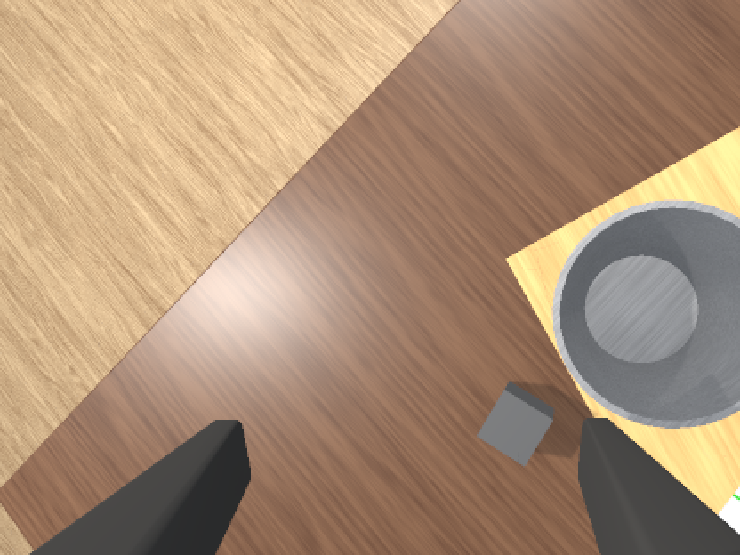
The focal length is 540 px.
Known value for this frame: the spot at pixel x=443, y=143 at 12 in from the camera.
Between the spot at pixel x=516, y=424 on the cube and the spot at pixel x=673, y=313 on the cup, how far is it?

3.9 in

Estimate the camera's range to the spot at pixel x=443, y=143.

12 in

